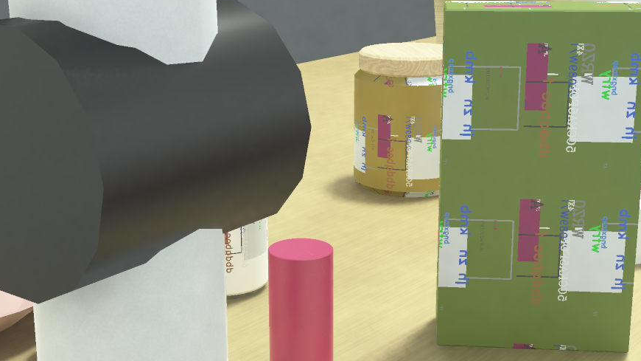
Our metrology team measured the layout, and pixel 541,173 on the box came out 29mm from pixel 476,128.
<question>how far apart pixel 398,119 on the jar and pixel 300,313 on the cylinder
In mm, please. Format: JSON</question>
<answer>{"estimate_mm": 238}</answer>
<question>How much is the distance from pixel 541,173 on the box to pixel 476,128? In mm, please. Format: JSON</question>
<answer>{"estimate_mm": 29}</answer>
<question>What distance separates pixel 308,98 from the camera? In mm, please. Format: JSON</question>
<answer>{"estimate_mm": 873}</answer>
